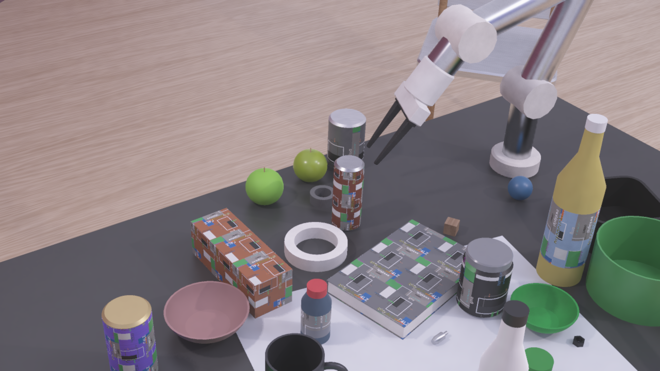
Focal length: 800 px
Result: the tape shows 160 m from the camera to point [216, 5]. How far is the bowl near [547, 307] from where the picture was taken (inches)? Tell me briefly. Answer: The depth is 51 in.
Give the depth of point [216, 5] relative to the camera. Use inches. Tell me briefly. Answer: It looks closer to 161.4 in, so I'd double-check that 160 m.
